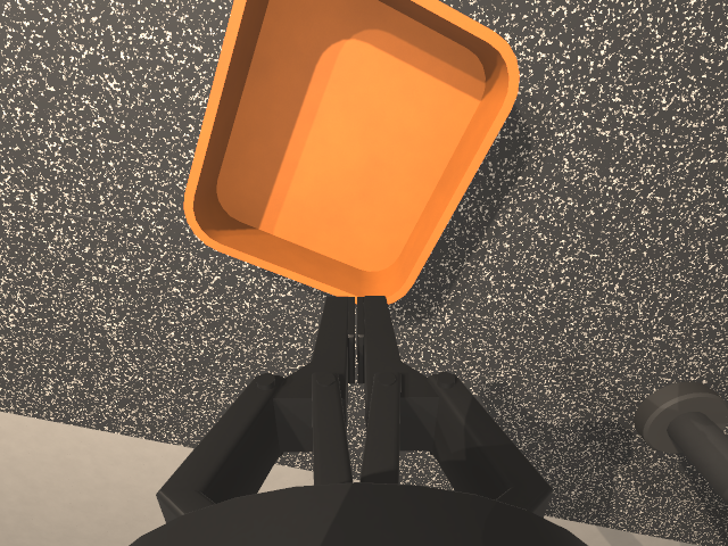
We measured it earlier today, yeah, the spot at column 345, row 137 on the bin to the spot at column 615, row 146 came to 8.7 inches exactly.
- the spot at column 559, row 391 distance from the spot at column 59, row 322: 20.6 inches
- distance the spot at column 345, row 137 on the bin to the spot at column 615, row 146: 8.7 inches
